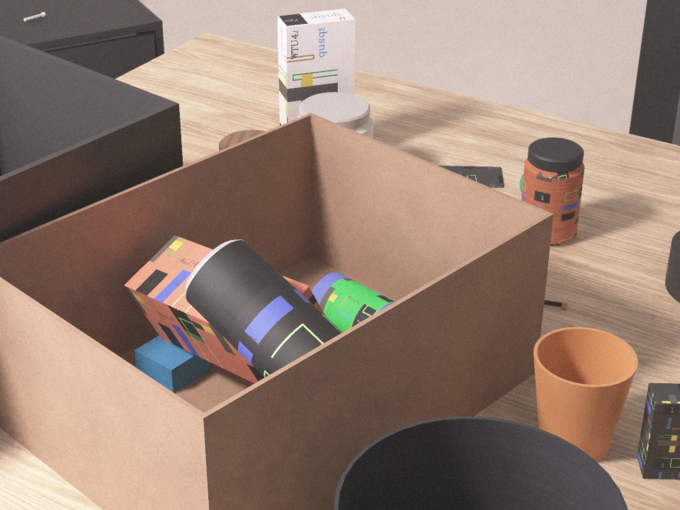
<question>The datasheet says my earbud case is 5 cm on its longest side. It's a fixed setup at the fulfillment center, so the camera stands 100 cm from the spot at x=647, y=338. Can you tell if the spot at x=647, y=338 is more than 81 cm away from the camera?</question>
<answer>yes</answer>
